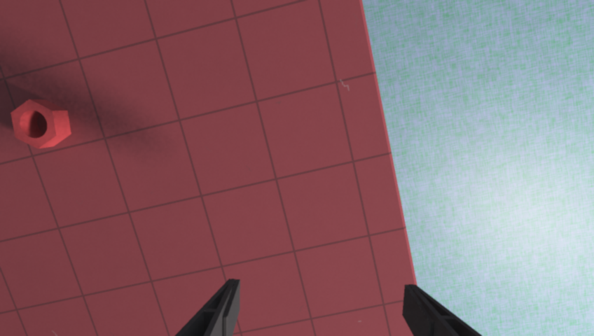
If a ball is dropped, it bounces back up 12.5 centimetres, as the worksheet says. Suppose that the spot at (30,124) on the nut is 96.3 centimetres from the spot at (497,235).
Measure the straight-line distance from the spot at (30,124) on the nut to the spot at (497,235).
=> 96.3 centimetres
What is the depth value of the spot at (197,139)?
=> 19.9 centimetres
